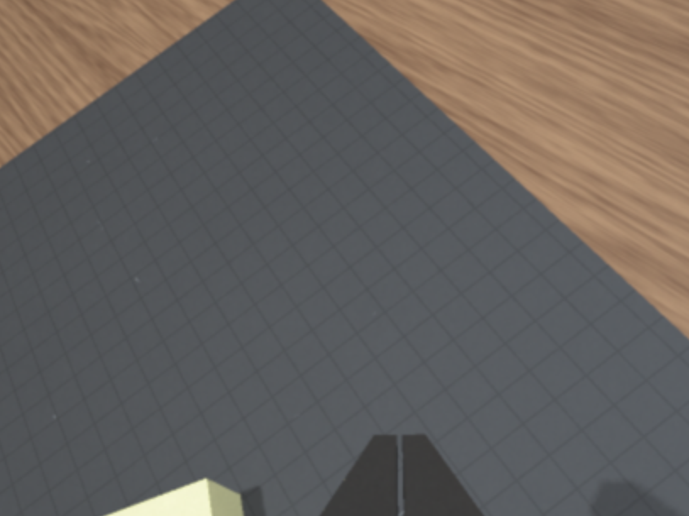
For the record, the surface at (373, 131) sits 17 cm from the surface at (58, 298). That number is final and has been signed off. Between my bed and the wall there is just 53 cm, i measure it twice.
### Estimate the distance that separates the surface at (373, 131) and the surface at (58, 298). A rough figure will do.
17 cm

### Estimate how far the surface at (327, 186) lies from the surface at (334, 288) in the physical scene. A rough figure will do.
5 cm

